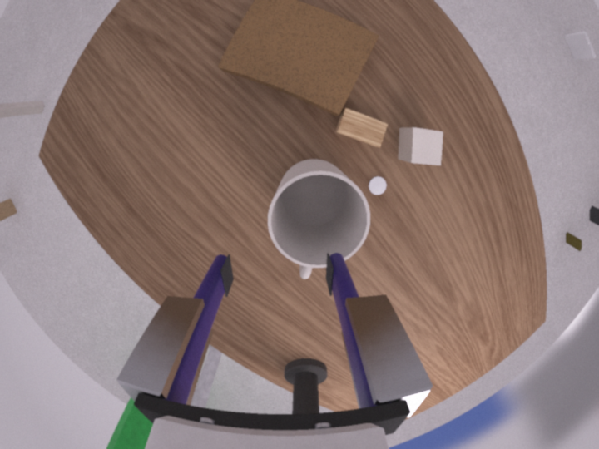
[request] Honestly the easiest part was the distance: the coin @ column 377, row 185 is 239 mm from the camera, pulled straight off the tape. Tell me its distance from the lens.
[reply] 239 mm
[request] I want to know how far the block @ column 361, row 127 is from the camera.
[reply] 207 mm
